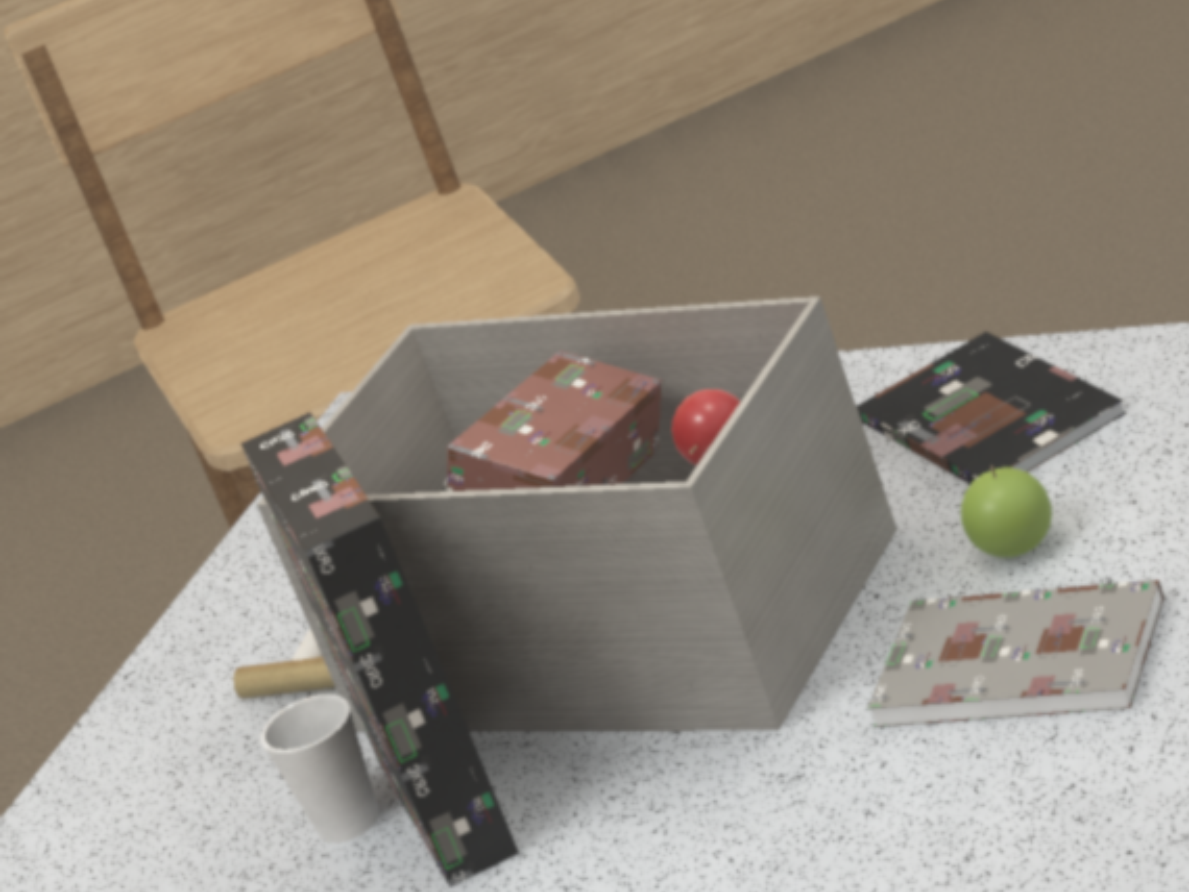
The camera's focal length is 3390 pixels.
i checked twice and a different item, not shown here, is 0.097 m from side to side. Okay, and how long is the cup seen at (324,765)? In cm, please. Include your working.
Depth: about 256.3 cm
Endpoints: (293, 705), (369, 827)
Size in the image = sqrt((369 - 293)^2 + (827 - 705)^2) = 144 px
True size = depth * size in the image / focal length = 256.3 * 144 / 3390 = 10.9 cm
